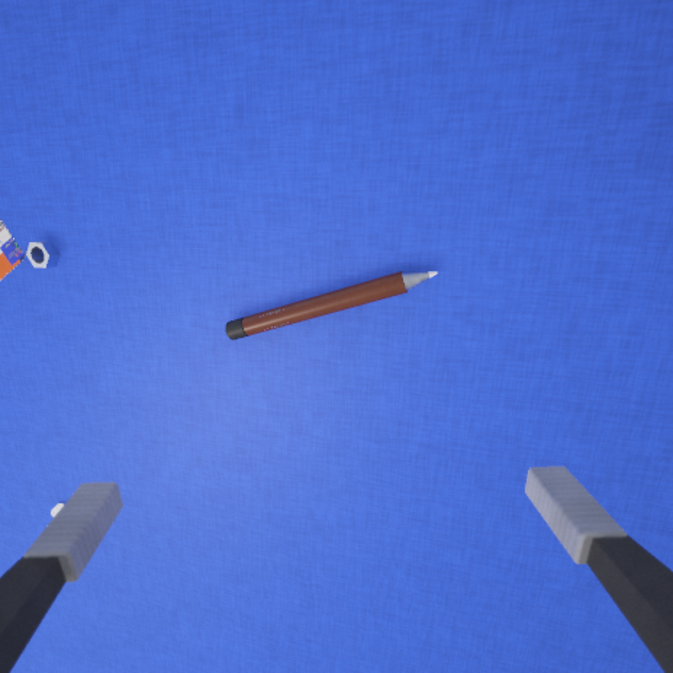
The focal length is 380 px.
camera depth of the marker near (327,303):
9.5 in.
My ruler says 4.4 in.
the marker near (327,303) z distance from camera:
4.4 in.
